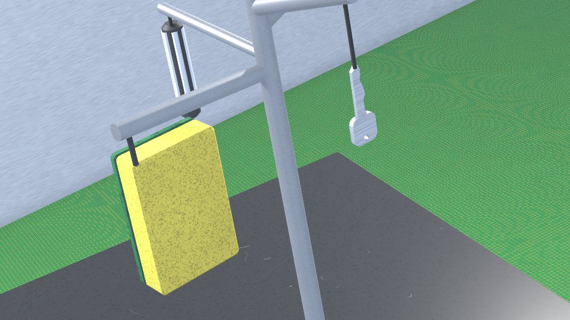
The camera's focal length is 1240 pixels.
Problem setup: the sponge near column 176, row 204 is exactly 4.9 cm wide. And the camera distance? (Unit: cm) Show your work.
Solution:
True span ≈ 4.9 cm (as stated)
Endpoints: (125, 218), (227, 193)
Span in the image = √((227 - 125)² + (218 - 193)²) = 105 px
Depth = focal length · true span / span in the image = 1240 · 4.9 / 105 = 57.9 cm
